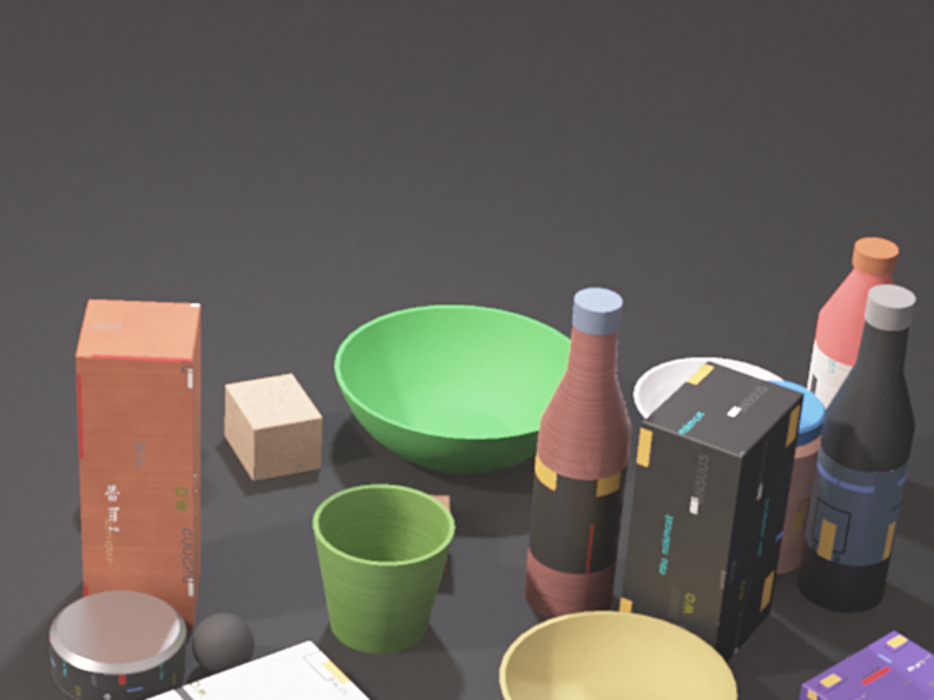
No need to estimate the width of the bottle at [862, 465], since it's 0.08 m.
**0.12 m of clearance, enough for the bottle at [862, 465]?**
yep

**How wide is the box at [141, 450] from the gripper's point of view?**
0.1 m

